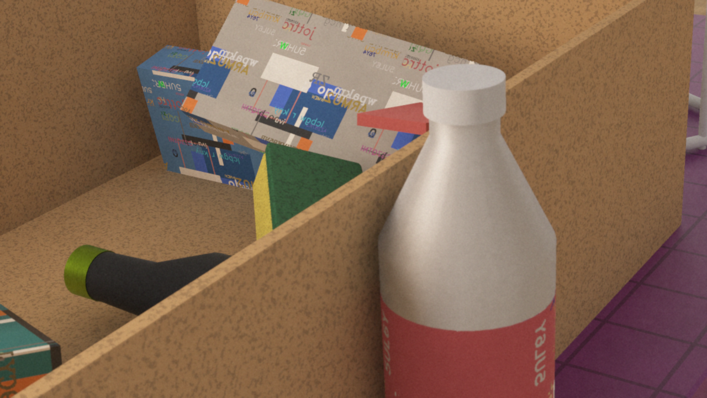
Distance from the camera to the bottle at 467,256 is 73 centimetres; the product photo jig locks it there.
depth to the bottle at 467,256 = 73 centimetres
